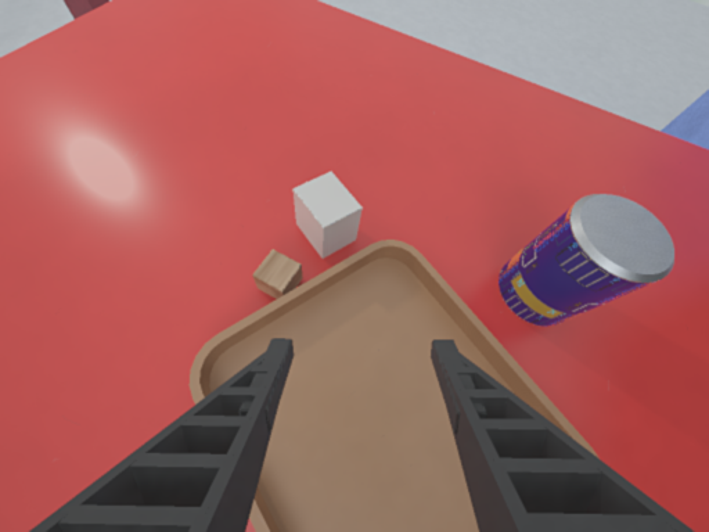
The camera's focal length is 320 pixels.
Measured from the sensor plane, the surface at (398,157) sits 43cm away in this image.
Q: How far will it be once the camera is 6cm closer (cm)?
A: 37cm
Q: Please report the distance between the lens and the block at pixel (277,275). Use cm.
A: 29.7cm
